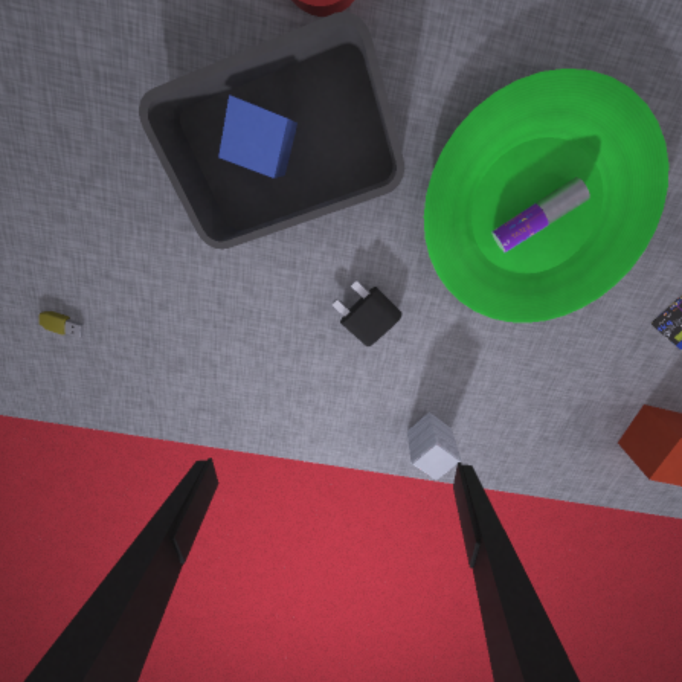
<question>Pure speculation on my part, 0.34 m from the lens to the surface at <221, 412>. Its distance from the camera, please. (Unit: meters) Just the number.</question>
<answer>0.37</answer>
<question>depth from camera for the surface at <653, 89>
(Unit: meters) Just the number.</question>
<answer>0.23</answer>
